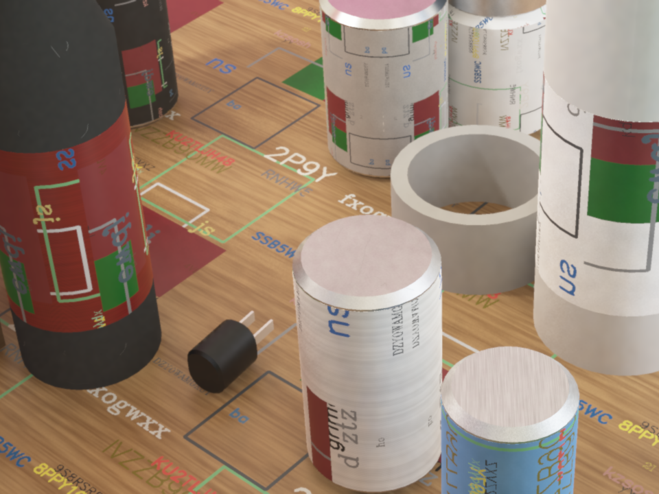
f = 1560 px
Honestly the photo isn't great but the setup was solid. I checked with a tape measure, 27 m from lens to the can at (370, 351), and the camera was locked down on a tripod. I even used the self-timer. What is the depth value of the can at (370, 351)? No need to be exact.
About 27 inches, going by the photo. Is 27 m a typo?
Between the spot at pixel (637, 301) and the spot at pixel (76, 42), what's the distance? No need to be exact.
Roughly 12 inches.
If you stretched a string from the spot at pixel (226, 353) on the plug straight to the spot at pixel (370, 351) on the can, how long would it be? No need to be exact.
About 5 inches.
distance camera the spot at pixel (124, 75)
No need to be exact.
Around 38 inches.
